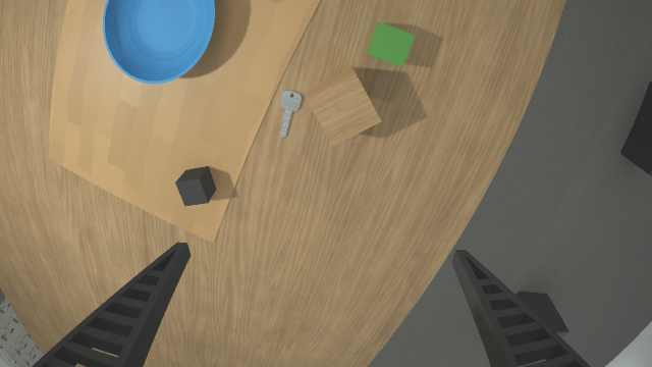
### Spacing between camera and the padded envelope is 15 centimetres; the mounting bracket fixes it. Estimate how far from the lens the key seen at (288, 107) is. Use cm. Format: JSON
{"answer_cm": 31.4}

